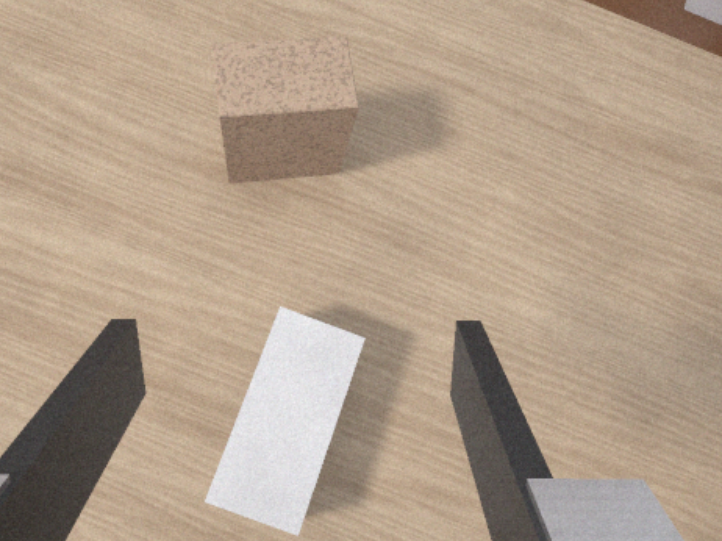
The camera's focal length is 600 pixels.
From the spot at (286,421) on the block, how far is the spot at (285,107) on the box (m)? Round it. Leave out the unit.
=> 0.16
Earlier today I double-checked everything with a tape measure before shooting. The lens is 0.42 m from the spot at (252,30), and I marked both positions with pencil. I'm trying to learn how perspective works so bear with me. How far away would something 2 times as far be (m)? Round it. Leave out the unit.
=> 0.84
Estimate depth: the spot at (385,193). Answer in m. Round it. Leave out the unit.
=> 0.41
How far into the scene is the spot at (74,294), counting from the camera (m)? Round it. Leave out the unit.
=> 0.36
